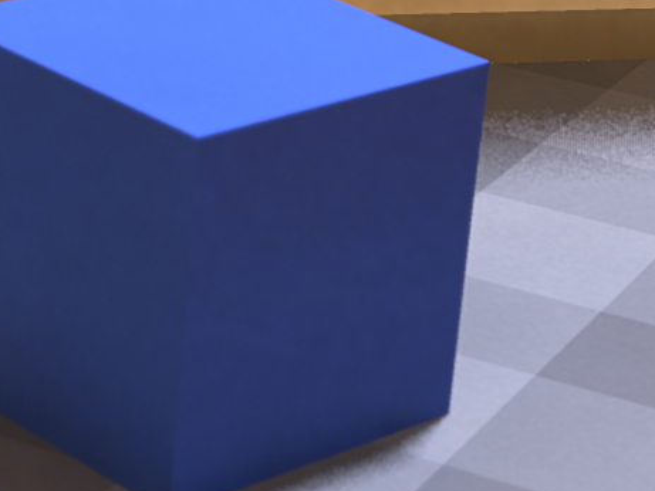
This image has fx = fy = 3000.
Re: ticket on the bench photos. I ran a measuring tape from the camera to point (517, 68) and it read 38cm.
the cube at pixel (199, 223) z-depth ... 25cm.
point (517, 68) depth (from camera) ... 38cm.
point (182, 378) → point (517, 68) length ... 13cm.
